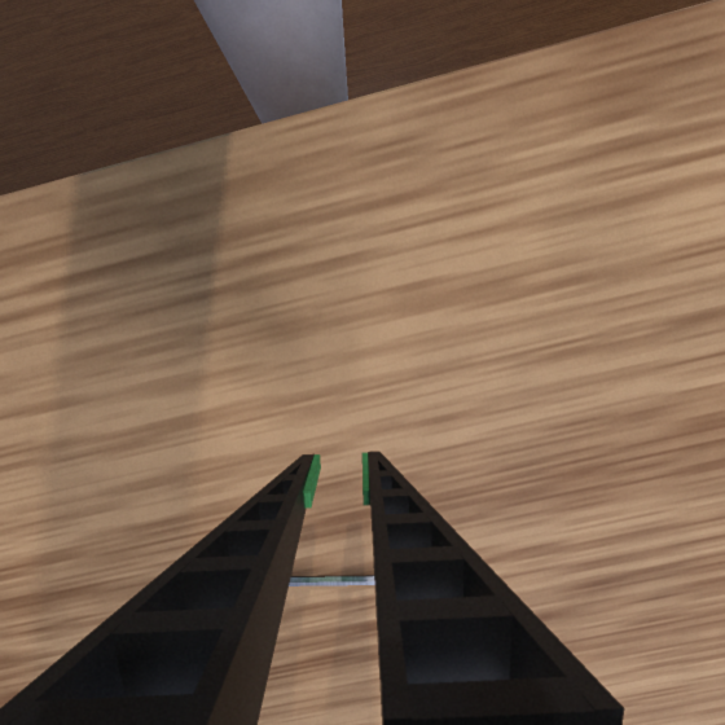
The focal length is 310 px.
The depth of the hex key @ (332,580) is 6.7 inches.
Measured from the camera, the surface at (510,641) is 2 inches away.
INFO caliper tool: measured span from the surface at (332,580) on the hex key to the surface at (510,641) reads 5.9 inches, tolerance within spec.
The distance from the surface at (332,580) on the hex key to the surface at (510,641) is 5.9 inches.
